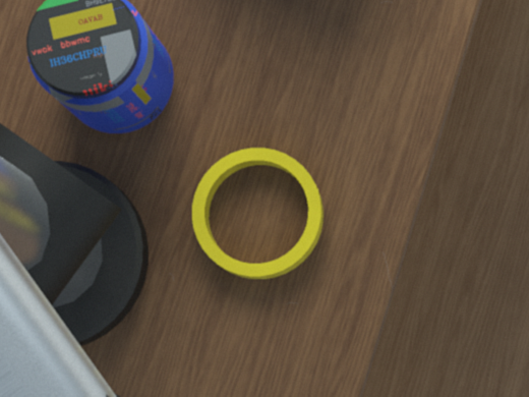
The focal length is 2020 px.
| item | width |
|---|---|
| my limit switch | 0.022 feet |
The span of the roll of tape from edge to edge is 0.3 feet.
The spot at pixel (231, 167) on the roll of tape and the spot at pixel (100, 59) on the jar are 0.5 feet apart.
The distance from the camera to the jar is 4.5 feet.
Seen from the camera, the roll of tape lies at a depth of 4.8 feet.
